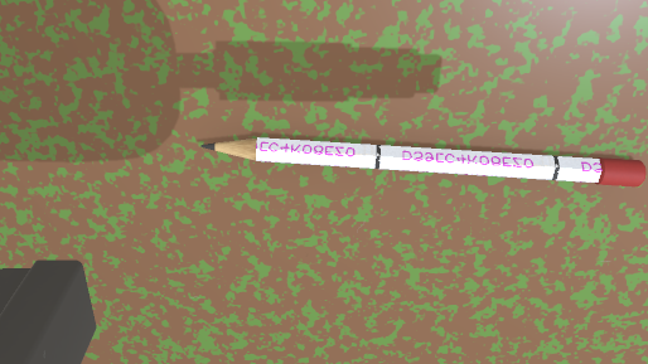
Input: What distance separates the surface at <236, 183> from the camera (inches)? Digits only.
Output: 8.3
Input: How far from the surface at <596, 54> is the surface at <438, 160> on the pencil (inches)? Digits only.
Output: 2.3
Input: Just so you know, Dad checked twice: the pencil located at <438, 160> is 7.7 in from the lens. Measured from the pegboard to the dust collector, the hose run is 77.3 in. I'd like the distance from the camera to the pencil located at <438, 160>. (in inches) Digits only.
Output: 7.7
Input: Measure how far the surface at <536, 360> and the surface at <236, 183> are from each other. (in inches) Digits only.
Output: 5.8
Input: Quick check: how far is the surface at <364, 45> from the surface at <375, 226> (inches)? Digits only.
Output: 2.7
